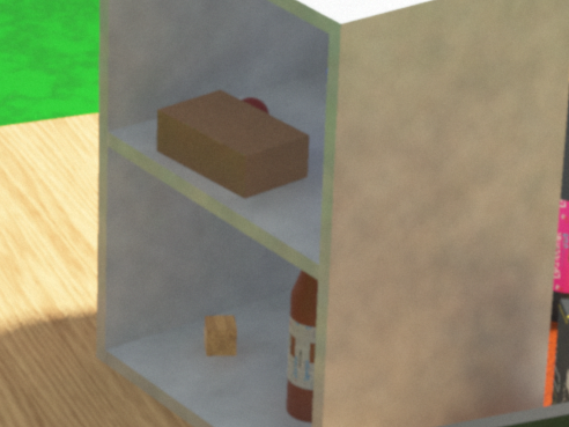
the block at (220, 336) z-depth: 3.5 m
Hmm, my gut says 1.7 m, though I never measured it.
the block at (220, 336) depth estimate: 3.5 m
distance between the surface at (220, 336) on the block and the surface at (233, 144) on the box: 0.3 m
